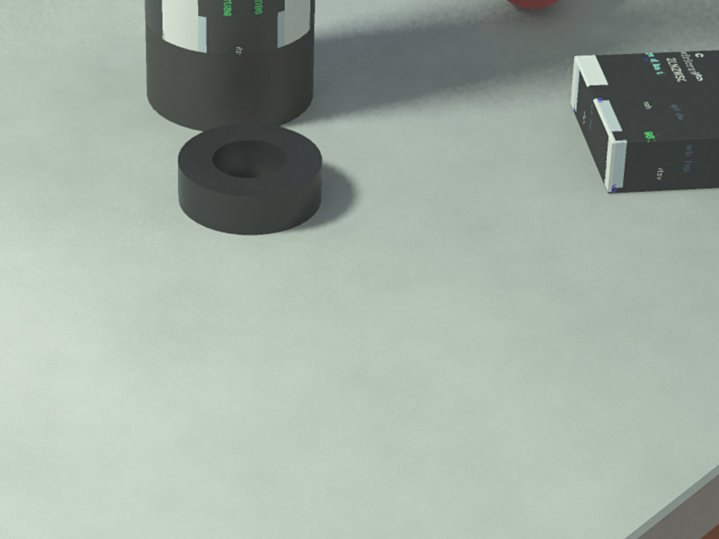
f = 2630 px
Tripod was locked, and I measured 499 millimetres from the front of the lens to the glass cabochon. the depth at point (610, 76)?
around 1168 millimetres
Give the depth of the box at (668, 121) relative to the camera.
around 1135 millimetres
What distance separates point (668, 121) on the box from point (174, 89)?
around 218 millimetres
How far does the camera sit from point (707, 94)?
around 1156 millimetres
